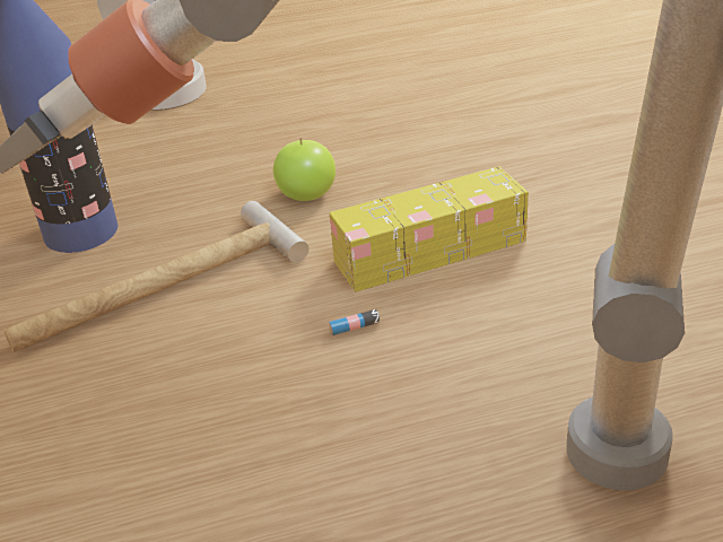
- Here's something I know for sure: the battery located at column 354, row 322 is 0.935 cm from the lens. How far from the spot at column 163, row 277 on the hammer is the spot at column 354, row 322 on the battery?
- Roughly 0.221 m.
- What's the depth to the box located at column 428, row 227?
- Roughly 0.984 m.
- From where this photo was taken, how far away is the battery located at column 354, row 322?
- Roughly 0.935 m. The 0.935 cm figure must have the wrong number or unit.
